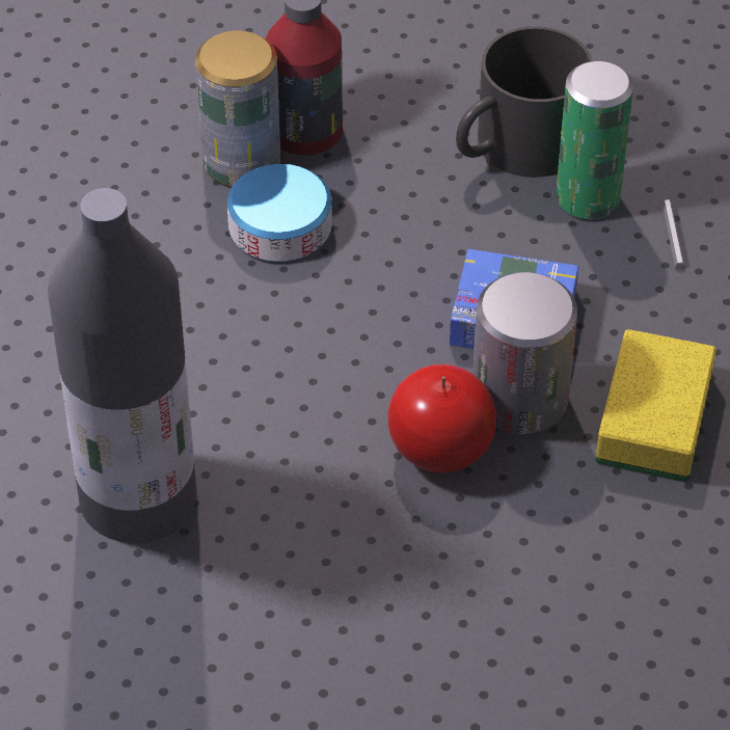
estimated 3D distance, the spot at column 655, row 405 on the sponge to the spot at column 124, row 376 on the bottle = 1.4 ft
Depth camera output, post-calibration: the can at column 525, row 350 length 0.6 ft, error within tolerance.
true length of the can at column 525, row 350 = 0.6 ft
